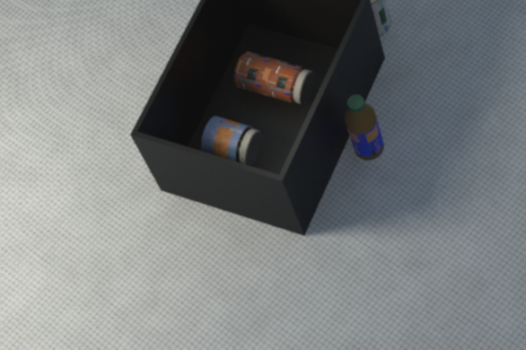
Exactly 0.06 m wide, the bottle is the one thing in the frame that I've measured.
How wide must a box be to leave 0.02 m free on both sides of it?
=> 0.1 m.
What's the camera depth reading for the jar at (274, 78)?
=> About 3.37 m.
